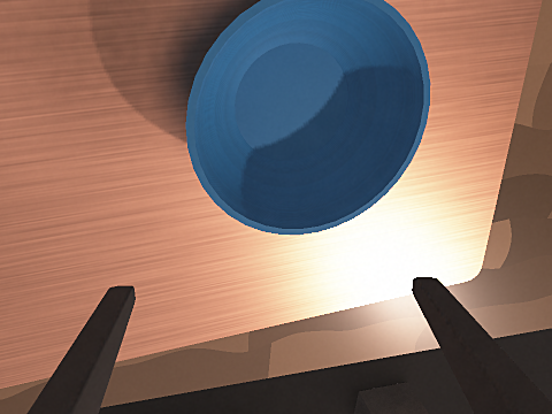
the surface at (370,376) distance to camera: 1.77 meters
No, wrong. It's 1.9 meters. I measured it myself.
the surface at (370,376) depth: 1.9 meters
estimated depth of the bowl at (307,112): 0.23 meters
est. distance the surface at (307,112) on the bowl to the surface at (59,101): 0.11 meters
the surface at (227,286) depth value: 0.27 meters
